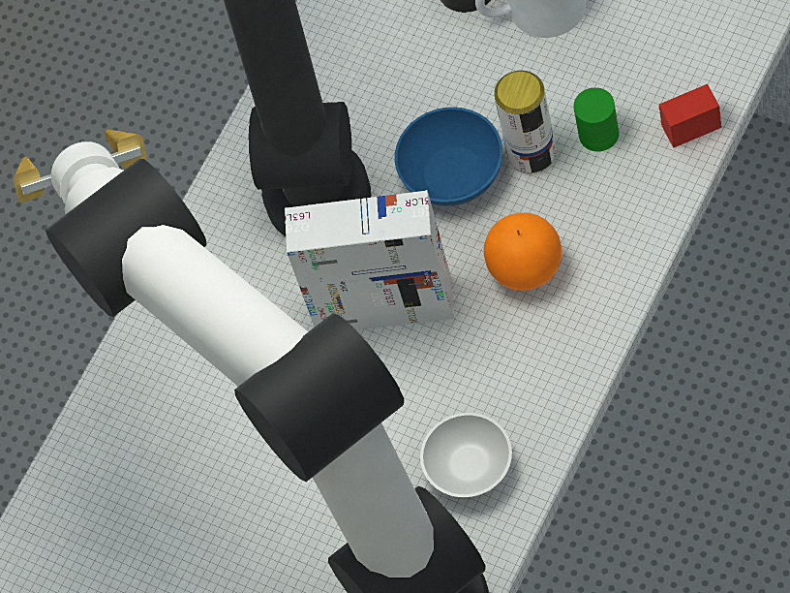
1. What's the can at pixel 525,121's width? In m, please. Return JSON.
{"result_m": 0.05}
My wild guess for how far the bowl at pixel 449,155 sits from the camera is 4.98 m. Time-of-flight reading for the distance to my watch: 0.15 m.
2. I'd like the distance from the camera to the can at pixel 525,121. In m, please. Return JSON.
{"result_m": 3.23}
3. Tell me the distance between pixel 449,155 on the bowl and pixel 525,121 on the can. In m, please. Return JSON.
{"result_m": 0.15}
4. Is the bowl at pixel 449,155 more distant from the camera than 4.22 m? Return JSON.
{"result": false}
